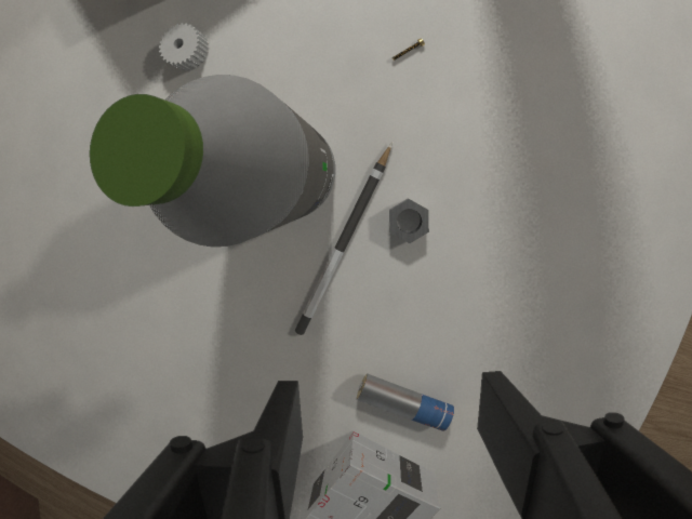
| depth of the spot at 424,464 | 34 centimeters. |
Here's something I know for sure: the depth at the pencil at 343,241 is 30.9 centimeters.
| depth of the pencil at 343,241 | 30.9 centimeters. |
